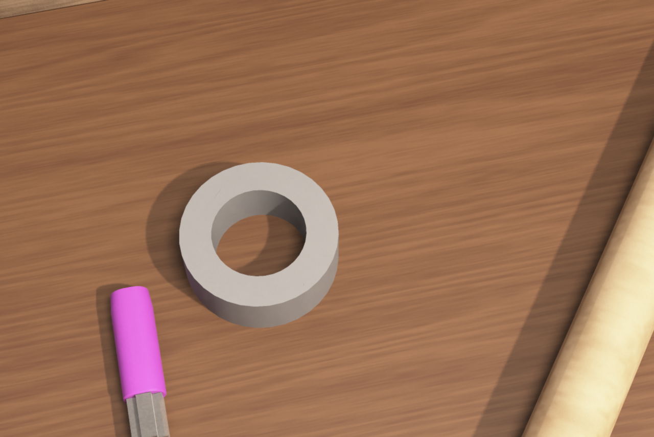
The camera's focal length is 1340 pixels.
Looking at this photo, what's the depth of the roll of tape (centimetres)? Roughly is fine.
46 cm
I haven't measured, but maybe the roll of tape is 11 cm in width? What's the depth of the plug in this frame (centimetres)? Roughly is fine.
43 cm
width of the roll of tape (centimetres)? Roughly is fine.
5 cm
